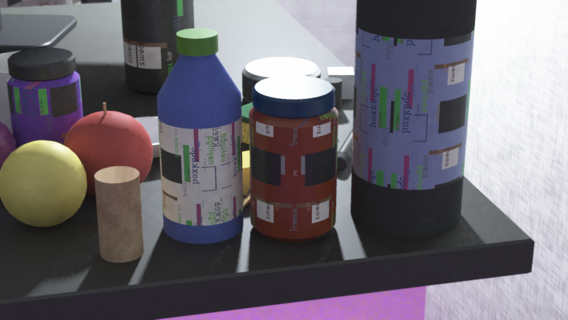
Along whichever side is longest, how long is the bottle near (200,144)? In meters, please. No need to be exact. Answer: Approx. 0.16 m
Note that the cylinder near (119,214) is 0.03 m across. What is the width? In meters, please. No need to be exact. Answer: 0.03 m
